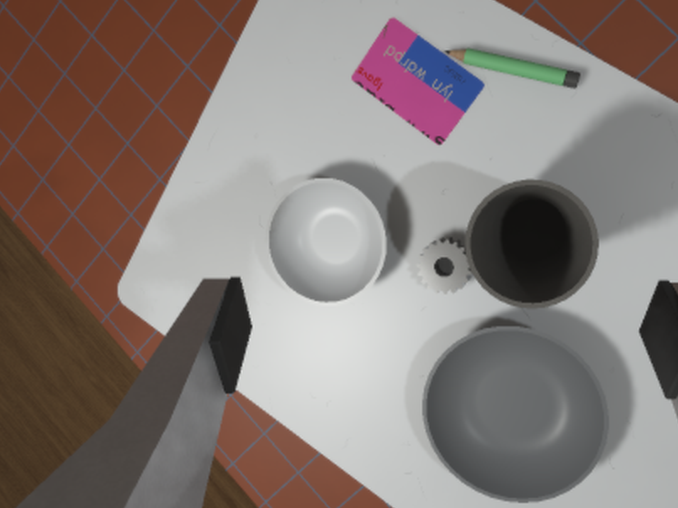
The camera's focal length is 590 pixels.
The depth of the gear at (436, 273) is 416 mm.
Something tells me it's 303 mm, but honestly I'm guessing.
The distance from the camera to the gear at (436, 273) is 416 mm.
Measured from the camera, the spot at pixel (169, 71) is 491 mm away.
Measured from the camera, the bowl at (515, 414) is 423 mm away.
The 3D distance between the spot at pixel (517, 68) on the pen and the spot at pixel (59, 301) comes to 1571 mm.
